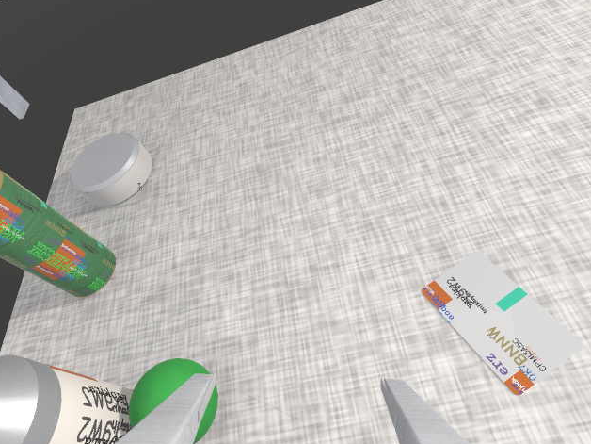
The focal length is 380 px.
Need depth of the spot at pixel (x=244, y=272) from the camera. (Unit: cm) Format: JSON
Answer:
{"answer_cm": 32.9}
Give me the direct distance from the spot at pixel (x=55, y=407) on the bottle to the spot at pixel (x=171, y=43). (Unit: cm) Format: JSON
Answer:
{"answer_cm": 258.2}
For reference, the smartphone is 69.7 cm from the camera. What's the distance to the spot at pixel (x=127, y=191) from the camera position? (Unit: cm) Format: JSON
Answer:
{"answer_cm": 41}
